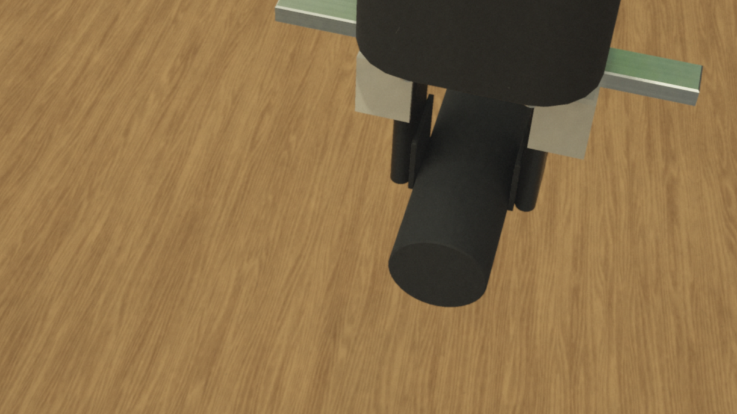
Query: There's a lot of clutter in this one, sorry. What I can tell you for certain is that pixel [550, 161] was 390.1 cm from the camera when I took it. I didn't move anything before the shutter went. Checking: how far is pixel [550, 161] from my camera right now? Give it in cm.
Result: 390.1 cm
